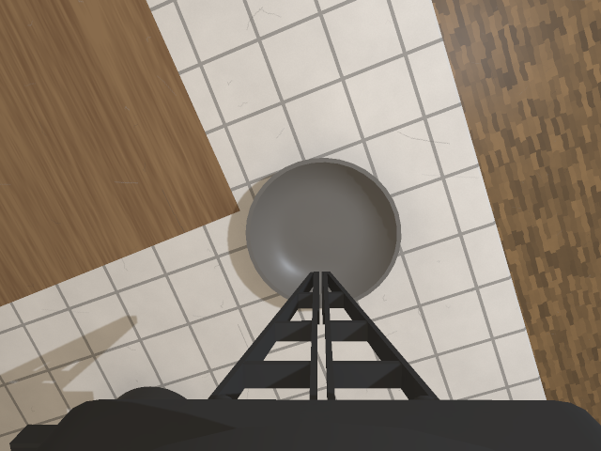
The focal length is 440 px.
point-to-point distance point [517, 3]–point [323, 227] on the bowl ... 99.3 cm
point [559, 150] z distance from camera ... 109.3 cm
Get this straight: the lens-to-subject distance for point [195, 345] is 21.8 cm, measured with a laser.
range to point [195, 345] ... 21.8 cm
